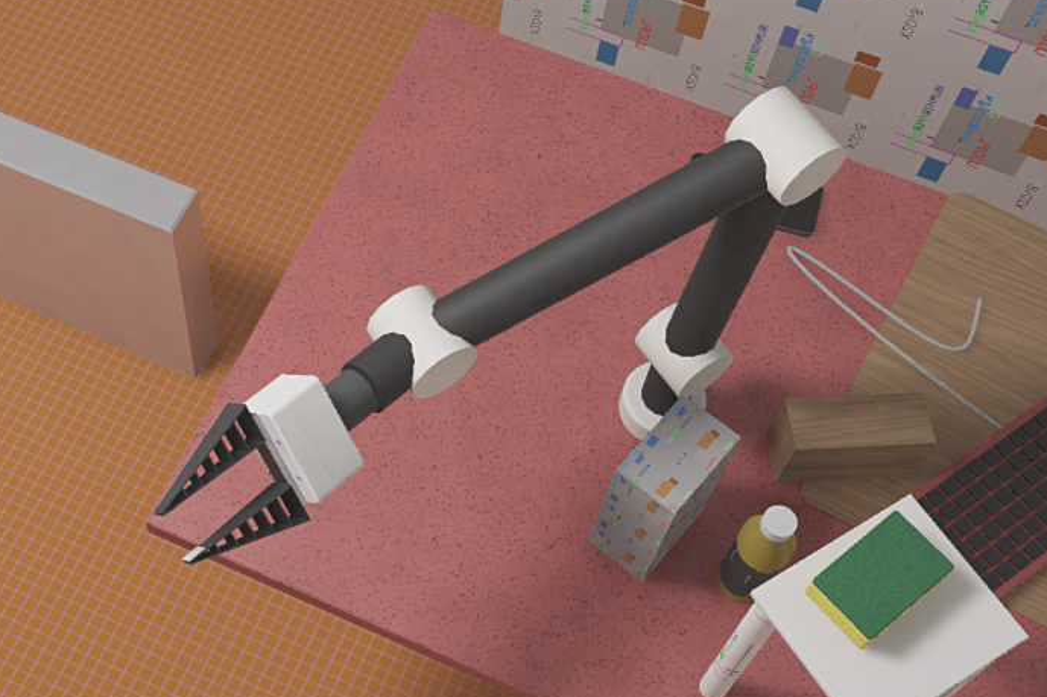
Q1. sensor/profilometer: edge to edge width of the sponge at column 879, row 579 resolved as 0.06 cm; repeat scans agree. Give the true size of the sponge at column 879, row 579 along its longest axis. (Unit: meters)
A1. Somewhere around 0.1 m.

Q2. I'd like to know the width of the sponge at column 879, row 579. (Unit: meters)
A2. Roughly 0.06 m. The 0.06 cm figure must have the wrong number or unit.

